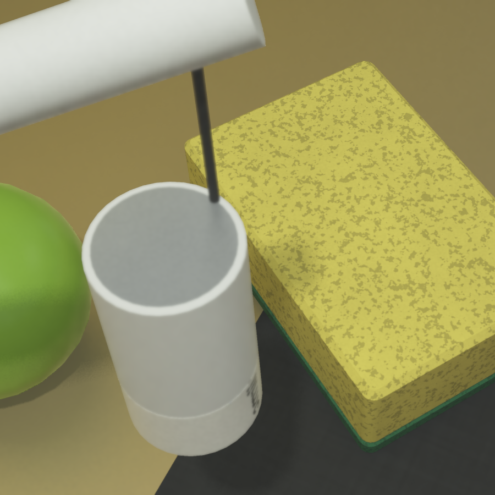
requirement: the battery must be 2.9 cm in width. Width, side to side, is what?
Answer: I'd put it at 2.5 cm.
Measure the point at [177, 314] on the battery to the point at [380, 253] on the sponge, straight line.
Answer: I'd say 16.8 cm.
